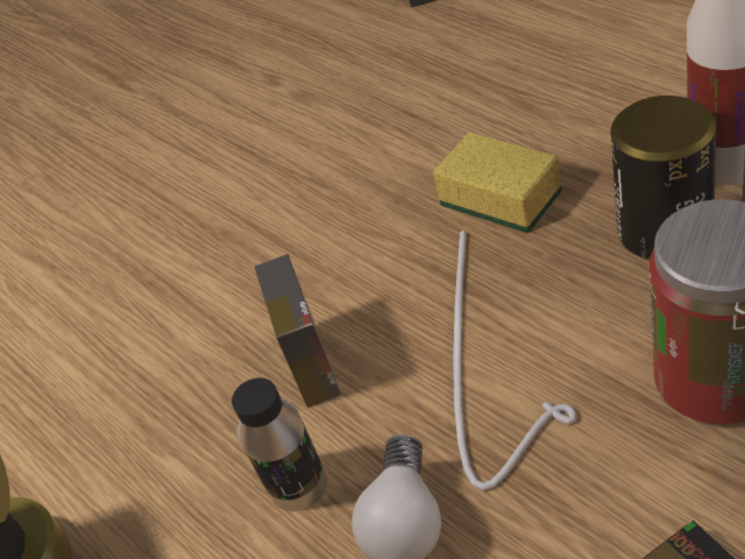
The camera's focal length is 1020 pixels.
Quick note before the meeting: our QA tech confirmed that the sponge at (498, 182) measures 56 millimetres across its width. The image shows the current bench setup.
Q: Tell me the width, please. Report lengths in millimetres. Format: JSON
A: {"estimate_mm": 56}
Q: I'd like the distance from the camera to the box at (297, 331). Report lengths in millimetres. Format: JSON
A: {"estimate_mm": 581}
